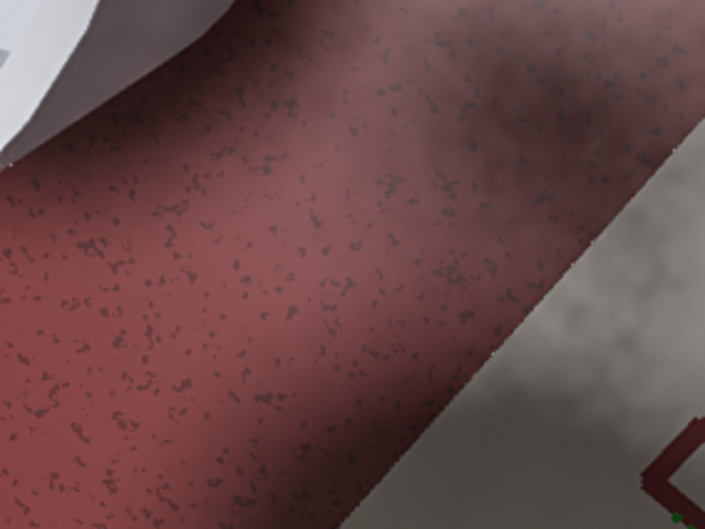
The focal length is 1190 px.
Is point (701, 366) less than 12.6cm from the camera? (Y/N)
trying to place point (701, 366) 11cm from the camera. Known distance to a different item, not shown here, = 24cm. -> N
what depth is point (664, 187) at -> Roughly 14.5cm from the viewpoint.
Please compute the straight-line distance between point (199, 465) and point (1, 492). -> Approximately 2.9cm.
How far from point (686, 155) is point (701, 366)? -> They're about 2.7cm apart.
